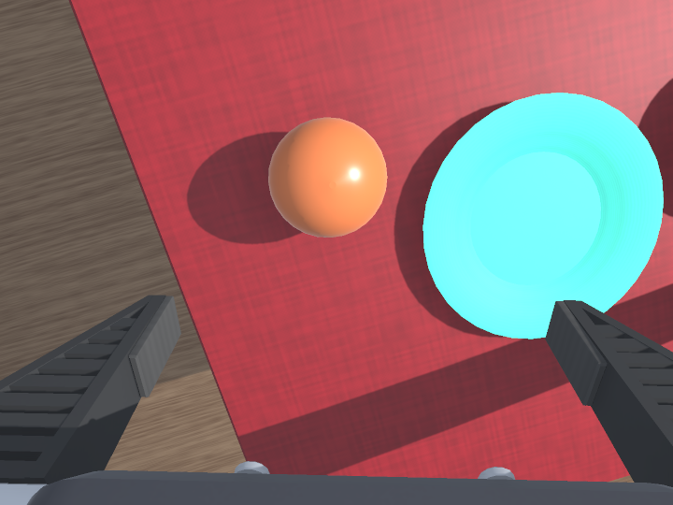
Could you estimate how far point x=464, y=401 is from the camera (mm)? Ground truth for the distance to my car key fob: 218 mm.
342 mm
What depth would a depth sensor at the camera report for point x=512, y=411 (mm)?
348 mm
